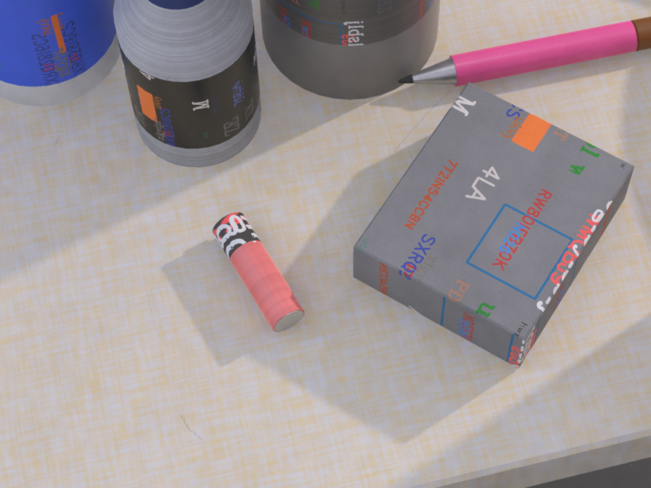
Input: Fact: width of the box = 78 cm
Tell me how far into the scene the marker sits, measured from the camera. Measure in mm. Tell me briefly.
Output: I'd say 697 mm.
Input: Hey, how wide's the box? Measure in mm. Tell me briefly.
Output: That 78 cm doesn't fit this picture. I'd estimate 78 mm.
